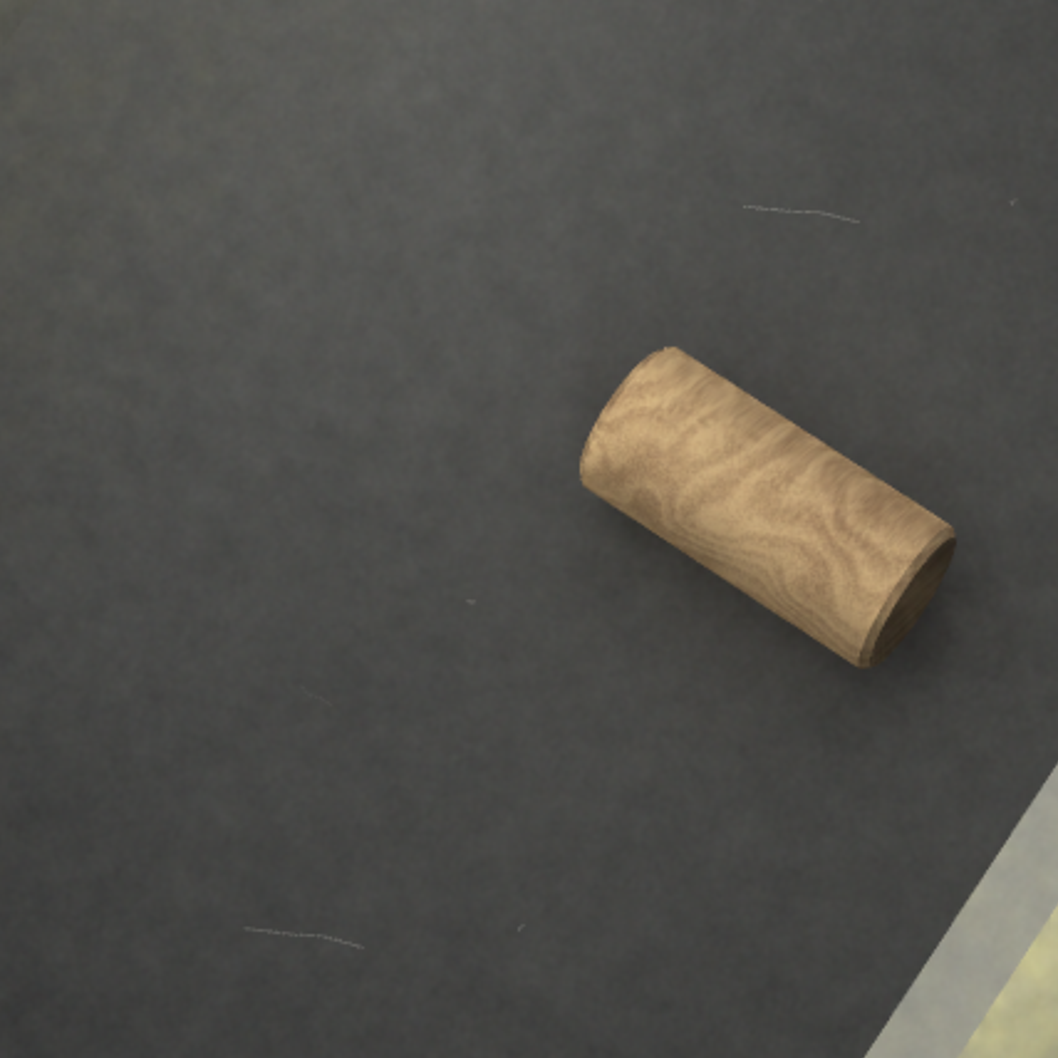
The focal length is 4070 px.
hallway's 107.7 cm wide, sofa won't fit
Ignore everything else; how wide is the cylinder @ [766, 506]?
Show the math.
Depth ~ 64.3 cm
Edge pixels: (720, 576), (811, 437)
Size in pixels = sqrt((811 - 720)**2 + (576 - 437)**2) = 166 px
Real size = depth * size in pixels / focal length = 64.3 * 166 / 4070 = 2.6 cm
